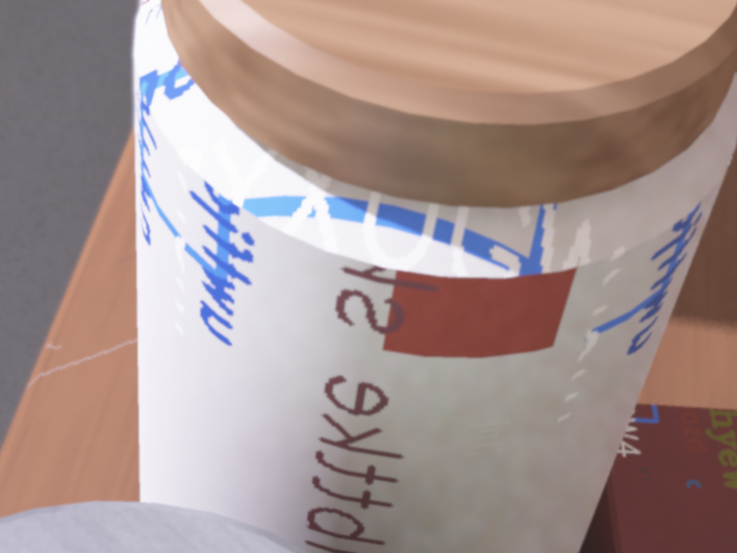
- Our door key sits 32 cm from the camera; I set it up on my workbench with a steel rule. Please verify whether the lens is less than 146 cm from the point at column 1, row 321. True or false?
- True
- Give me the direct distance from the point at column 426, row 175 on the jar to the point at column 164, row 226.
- 4 cm
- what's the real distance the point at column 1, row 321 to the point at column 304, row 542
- 92 cm
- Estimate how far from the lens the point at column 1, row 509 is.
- 27 cm
